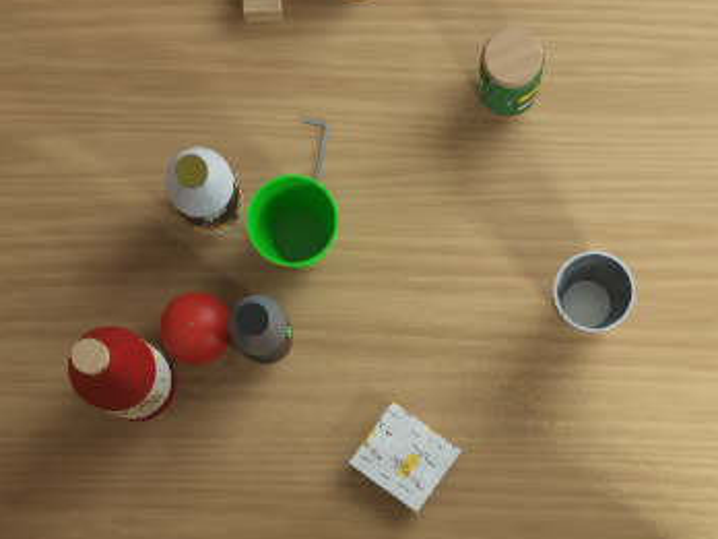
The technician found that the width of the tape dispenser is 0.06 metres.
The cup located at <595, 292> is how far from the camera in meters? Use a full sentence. The cup located at <595, 292> has a depth from the camera of 2.08 metres.
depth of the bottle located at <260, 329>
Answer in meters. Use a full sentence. The bottle located at <260, 329> is at a depth of 1.91 metres.
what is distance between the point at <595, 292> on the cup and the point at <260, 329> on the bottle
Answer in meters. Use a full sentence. Going straight from the point at <595, 292> on the cup to the point at <260, 329> on the bottle covers 0.36 metres.
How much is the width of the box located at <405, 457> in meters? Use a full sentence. The span of the box located at <405, 457> from edge to edge is 0.08 metres.
